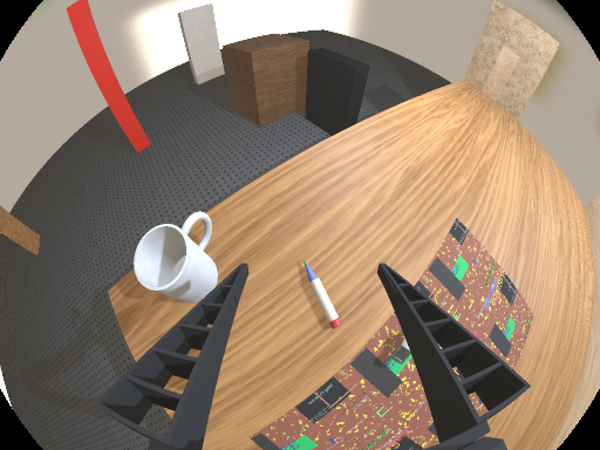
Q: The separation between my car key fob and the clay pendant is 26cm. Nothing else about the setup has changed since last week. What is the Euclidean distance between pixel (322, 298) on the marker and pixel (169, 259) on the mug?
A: 20cm
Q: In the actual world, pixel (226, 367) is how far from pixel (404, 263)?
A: 26.7cm
